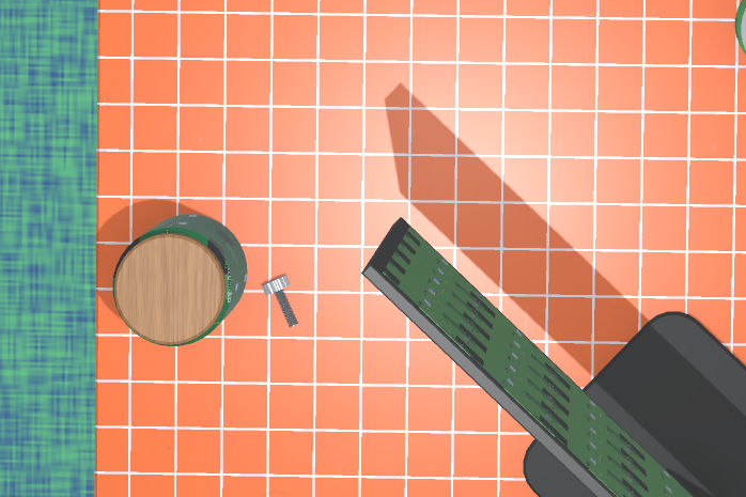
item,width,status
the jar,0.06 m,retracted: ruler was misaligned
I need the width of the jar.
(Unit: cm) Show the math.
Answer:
Depth: about 263.2 cm
Opposite edges: (137, 237), (221, 321)
Size in the image = sqrt((221 - 137)^2 + (321 - 237)^2) = 119 px
Focal length: about 3870 px
Physical size = depth * size in the image / focal length = 263.2 * 119 / 3870 = 8.1 cm
